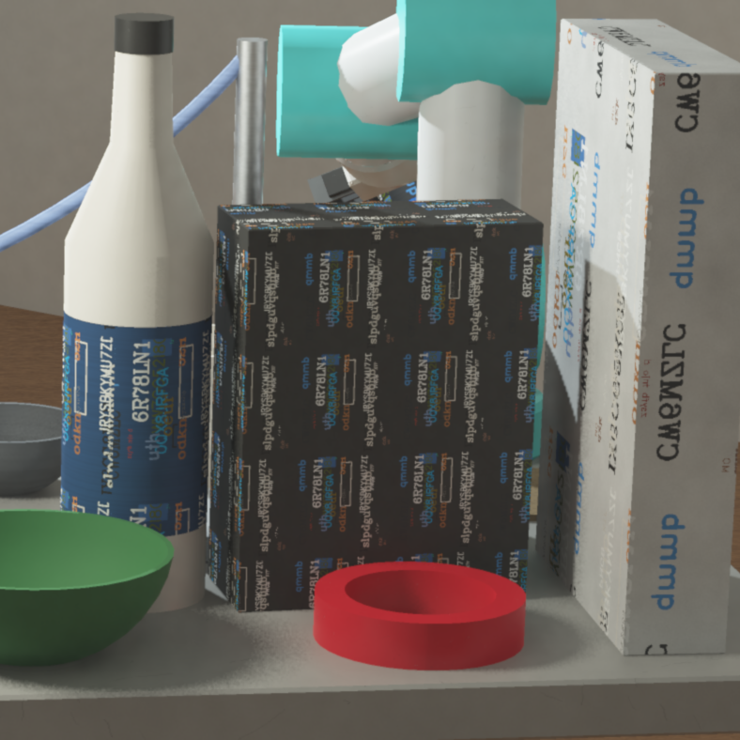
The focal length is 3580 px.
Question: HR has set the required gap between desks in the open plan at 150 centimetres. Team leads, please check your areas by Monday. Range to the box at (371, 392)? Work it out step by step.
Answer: Actual size ≈ 16.6 cm
Opposite edges: (212, 401), (533, 409)
Apparent size = √((533 - 212)² + (409 - 401)²) = 321 px
Distance from the camera = focal length × actual size / apparent size = 3580 × 16.6 / 321 = 185.1 cm
